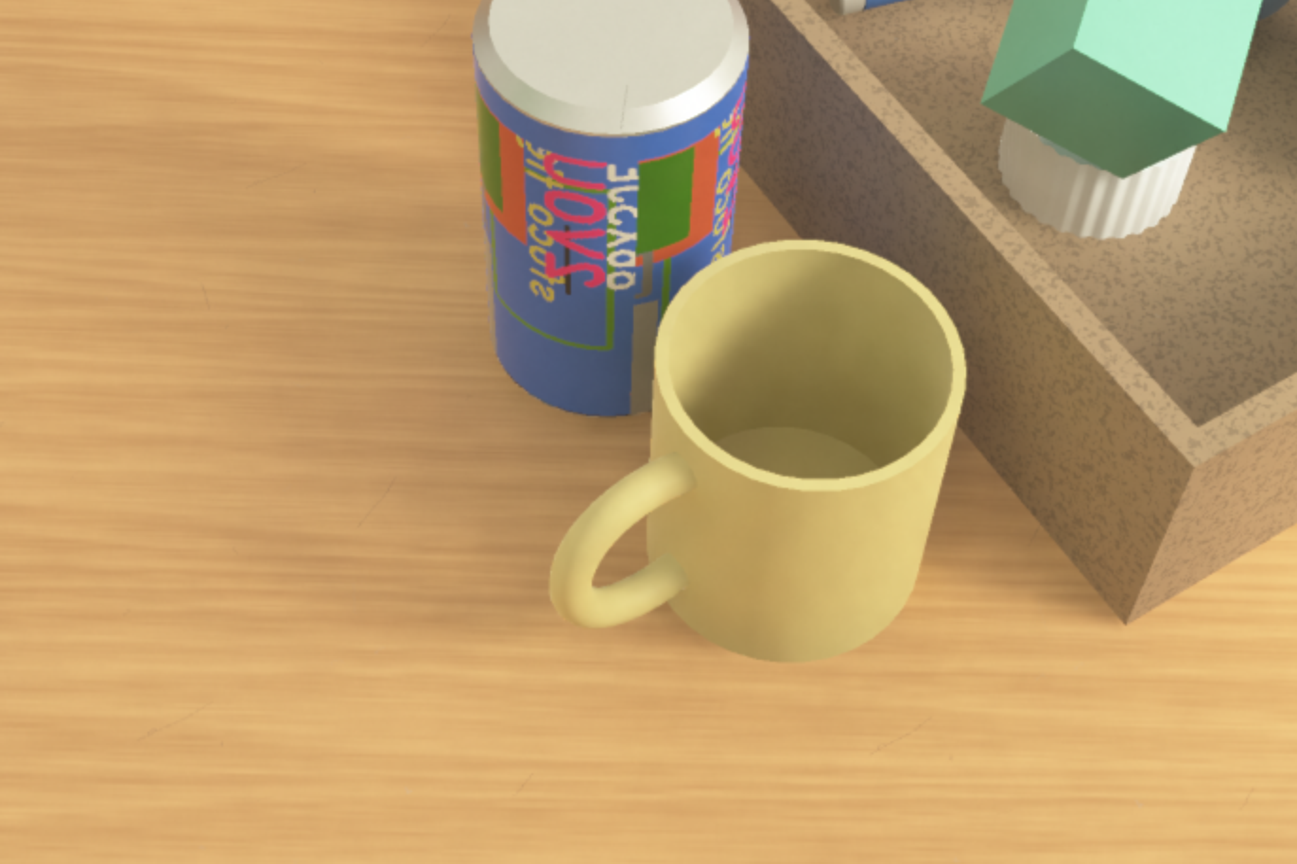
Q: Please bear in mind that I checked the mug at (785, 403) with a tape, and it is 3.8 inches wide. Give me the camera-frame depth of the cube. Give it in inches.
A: 28.5 inches
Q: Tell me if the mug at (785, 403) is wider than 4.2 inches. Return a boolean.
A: False
